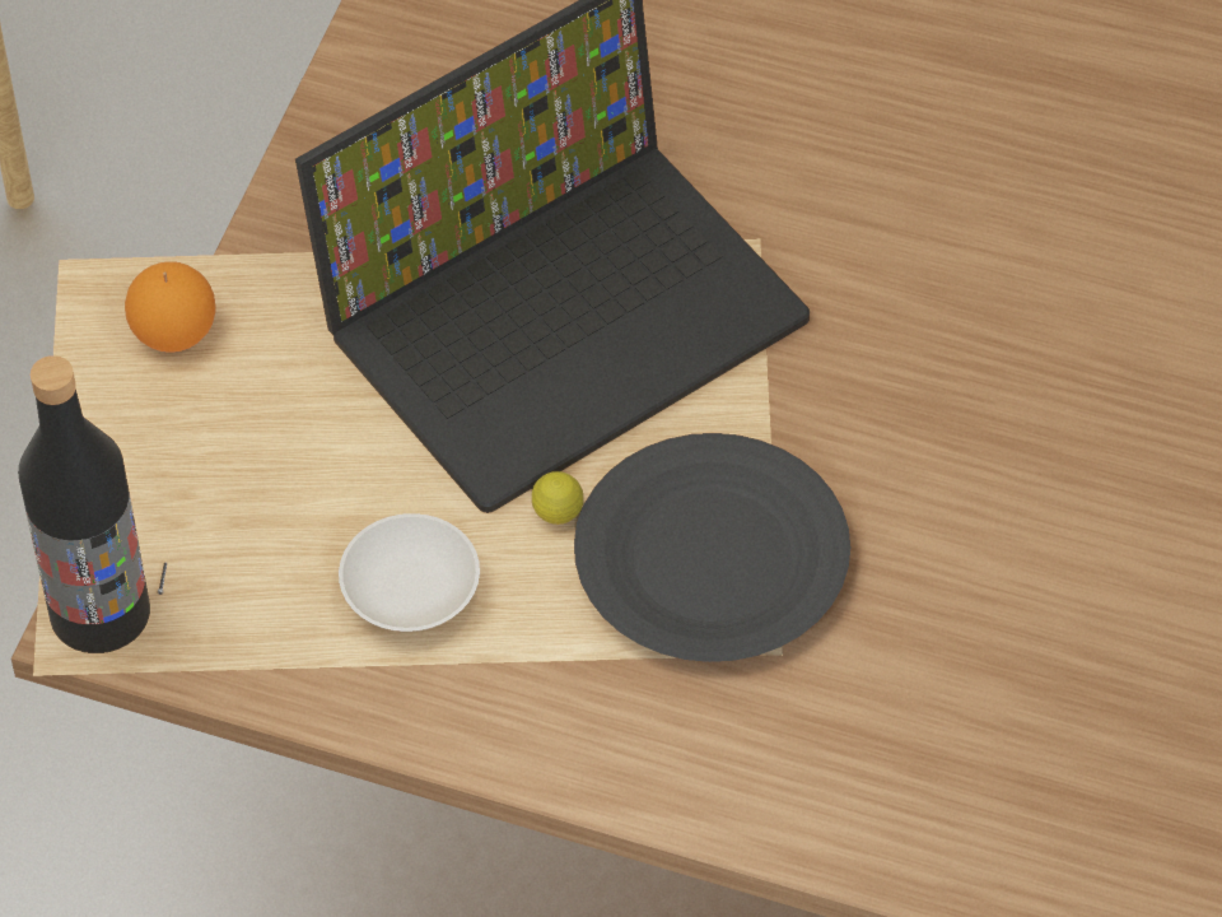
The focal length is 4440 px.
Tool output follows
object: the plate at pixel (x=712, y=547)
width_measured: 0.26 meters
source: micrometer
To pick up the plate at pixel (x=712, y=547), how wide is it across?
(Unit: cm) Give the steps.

Actual span = 26.0 cm (your figure)
No estimate is needed, so the answer is 26.0 cm.
